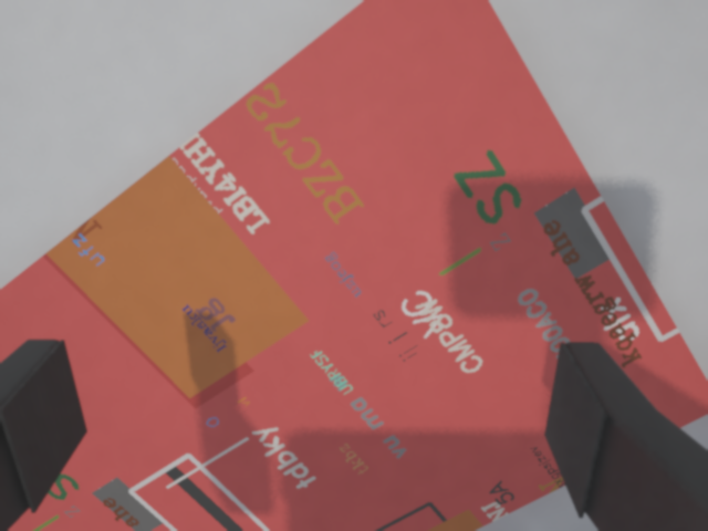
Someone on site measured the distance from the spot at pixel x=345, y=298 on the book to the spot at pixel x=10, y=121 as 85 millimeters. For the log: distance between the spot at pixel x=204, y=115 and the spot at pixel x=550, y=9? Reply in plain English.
It comes to 77 millimeters.
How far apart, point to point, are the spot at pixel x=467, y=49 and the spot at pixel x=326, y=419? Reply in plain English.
Straight line: 95 millimeters.
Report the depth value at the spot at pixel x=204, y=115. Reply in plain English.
The camera is 126 millimeters from the spot at pixel x=204, y=115.
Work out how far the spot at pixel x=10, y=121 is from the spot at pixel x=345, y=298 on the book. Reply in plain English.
It comes to 85 millimeters.
